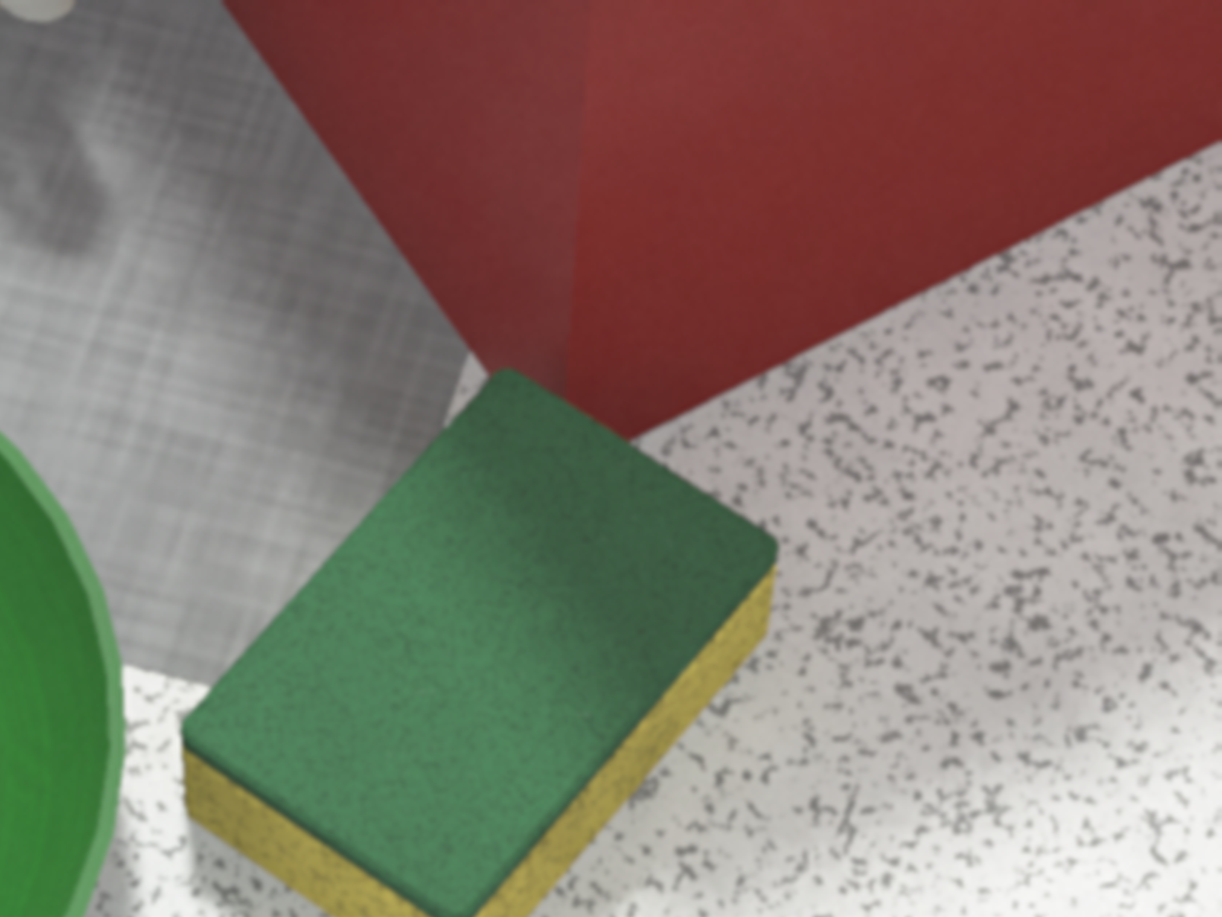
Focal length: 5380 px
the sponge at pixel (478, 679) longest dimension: 10.3 cm.
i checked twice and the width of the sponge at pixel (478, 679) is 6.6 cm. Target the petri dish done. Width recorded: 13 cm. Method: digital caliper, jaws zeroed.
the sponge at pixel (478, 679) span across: 6.6 cm.
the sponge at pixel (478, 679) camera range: 91.8 cm.
